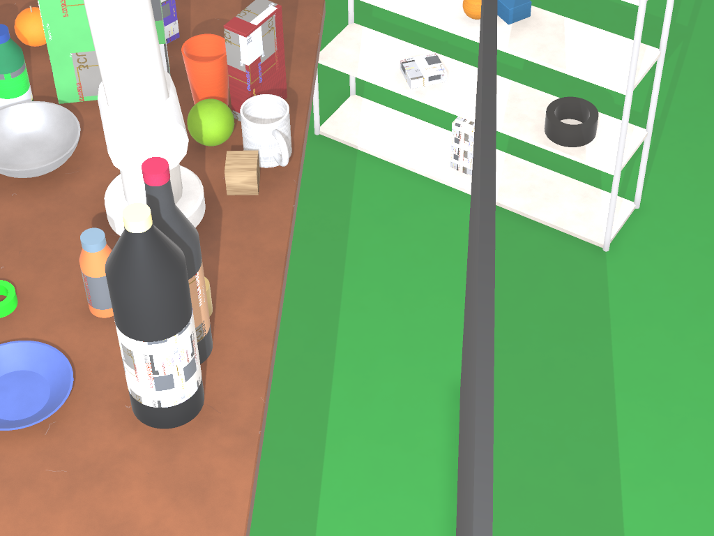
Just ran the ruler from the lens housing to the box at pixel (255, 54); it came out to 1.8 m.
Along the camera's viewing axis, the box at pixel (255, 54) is 1.8 m out.
